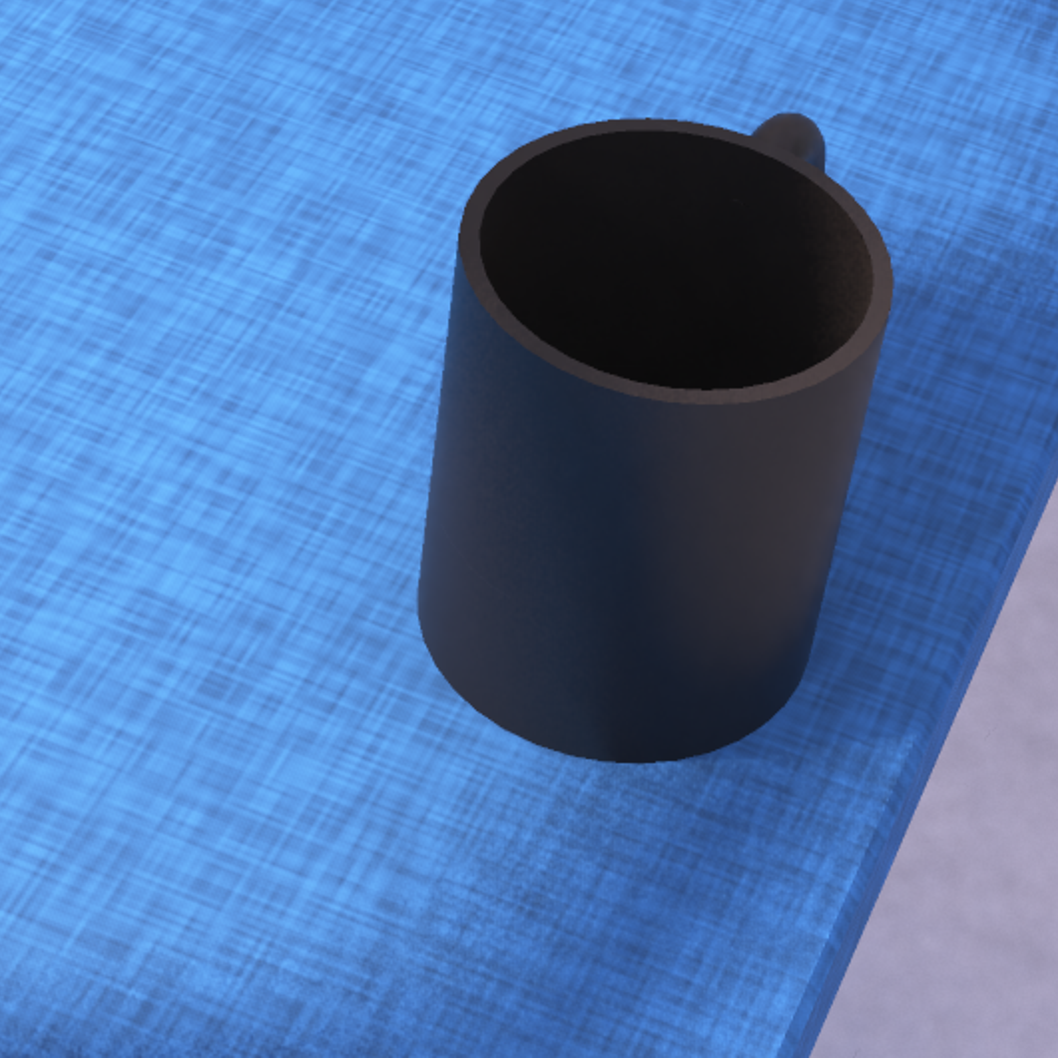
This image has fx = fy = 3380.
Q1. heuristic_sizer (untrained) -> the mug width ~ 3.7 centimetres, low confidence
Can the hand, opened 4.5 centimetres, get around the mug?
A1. no

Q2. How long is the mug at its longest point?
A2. 10 centimetres

